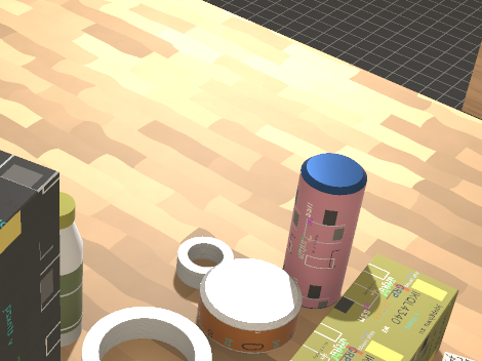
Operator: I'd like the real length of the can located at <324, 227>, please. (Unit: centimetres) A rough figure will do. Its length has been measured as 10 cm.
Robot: Using the given value, 10 cm.
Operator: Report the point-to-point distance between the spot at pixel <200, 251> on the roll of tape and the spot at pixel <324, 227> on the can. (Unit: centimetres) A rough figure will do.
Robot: Straight line: 10 cm.
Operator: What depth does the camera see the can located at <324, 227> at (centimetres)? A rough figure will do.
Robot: The camera is 58 cm from the can located at <324, 227>.
